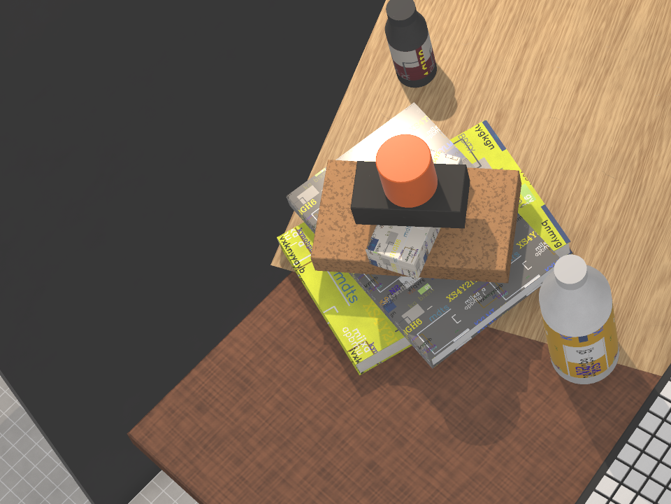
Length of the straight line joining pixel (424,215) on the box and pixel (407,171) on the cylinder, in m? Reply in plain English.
Looks like 0.06 meters.
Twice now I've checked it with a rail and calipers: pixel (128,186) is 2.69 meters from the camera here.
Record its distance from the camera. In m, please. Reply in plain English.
Based on your figure, 2.69 meters.
